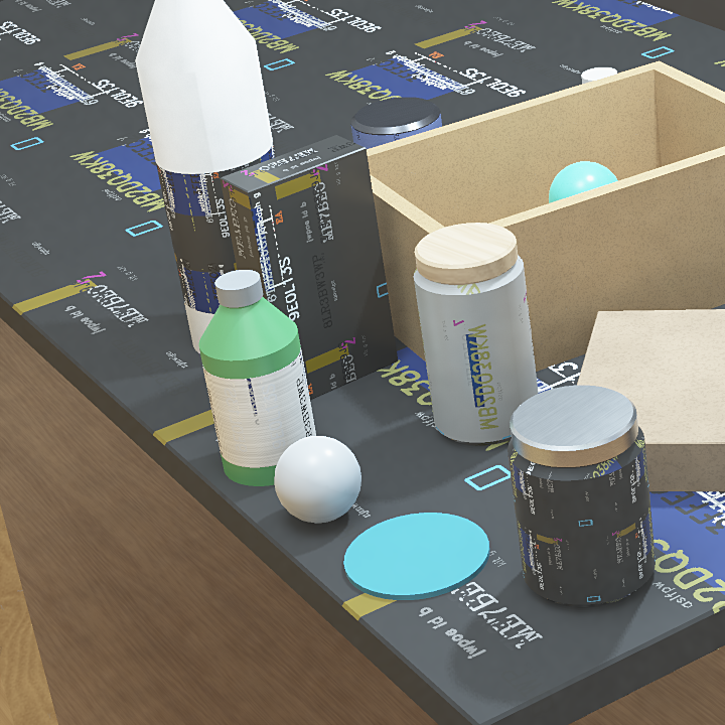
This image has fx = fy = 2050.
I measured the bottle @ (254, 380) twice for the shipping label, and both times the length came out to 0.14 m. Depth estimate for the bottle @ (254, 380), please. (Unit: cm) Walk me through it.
Physical size ≈ 14.0 cm (given)
Endpoints: (236, 271), (273, 478)
Size in pixels = sqrt((273 - 236)^2 + (478 - 271)^2) = 210 px
Depth = focal length * physical size / size in pixels = 2050 * 14.0 / 210 = 136.7 cm
